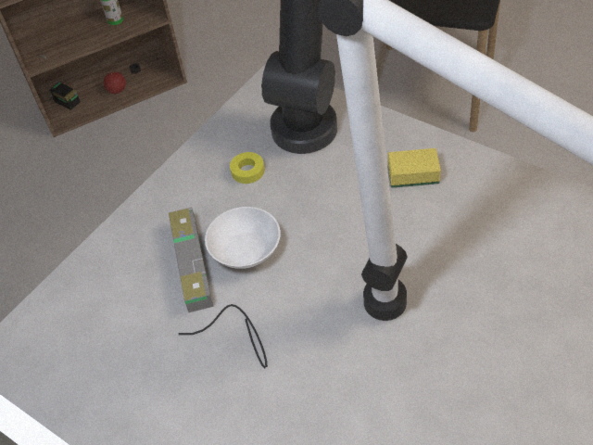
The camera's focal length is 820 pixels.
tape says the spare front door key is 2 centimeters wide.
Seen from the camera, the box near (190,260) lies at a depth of 138 centimeters.
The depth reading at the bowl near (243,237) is 144 centimeters.
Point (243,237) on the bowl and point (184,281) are 14 centimeters apart.
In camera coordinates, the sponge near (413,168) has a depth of 146 centimeters.
